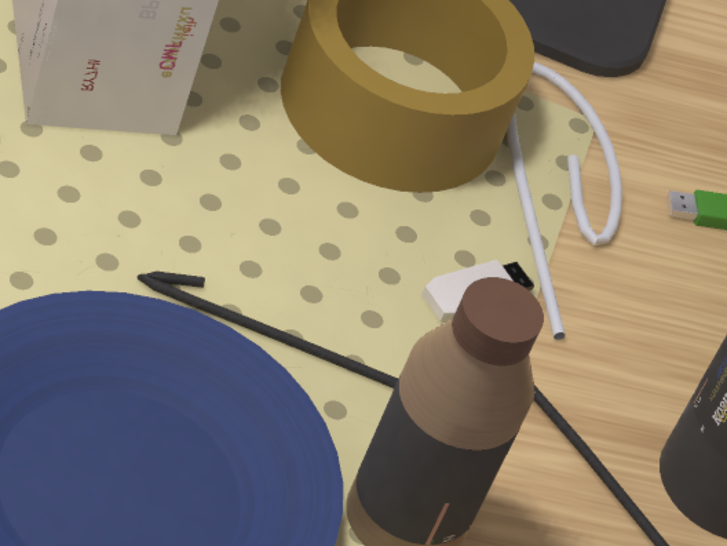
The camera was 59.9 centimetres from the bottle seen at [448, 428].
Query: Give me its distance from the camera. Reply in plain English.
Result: Along the camera's viewing axis, the bottle seen at [448, 428] is 59.9 centimetres out.
